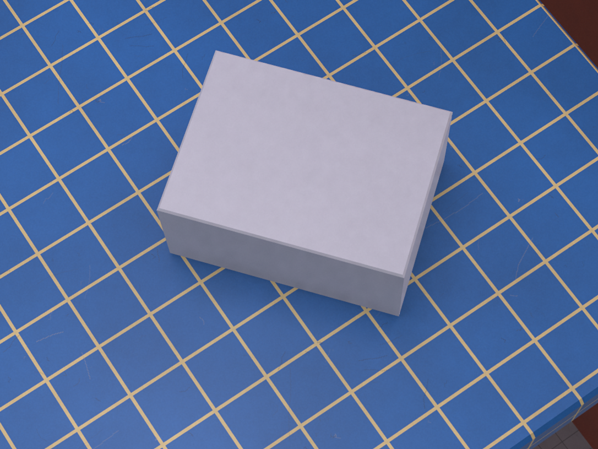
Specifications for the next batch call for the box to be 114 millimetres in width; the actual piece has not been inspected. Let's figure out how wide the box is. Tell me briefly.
96 millimetres wide.
